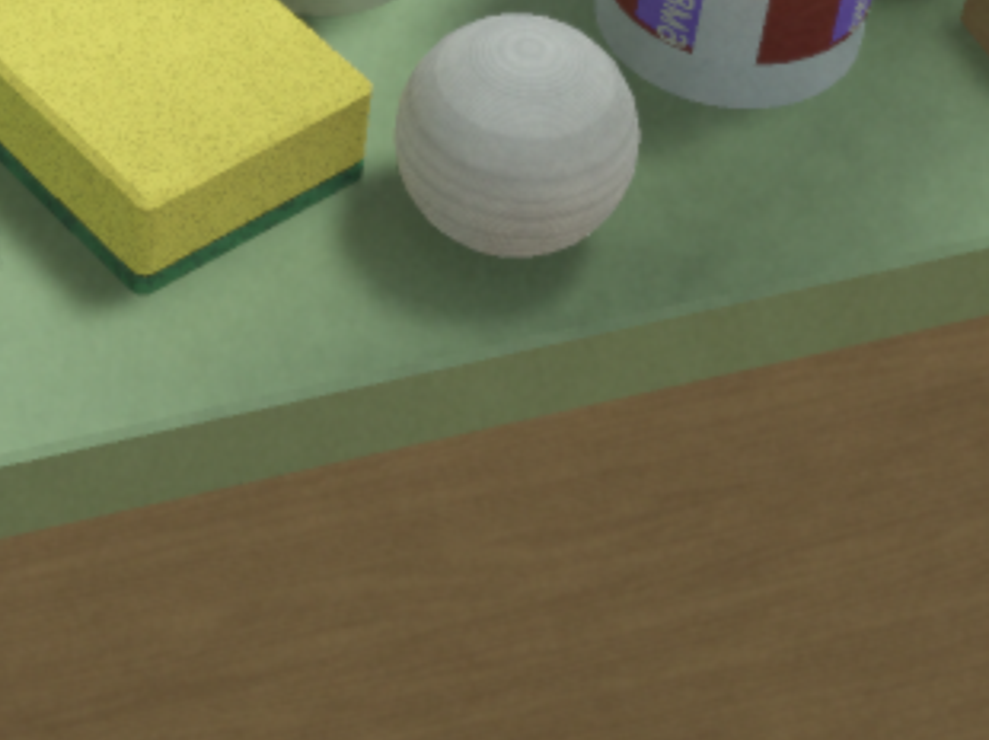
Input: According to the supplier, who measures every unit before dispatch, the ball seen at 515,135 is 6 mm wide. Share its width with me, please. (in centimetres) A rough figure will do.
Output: Roughly 6 cm. The 6 mm figure must have the wrong number or unit.
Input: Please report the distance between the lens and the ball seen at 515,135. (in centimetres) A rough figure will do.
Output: Around 79 cm.
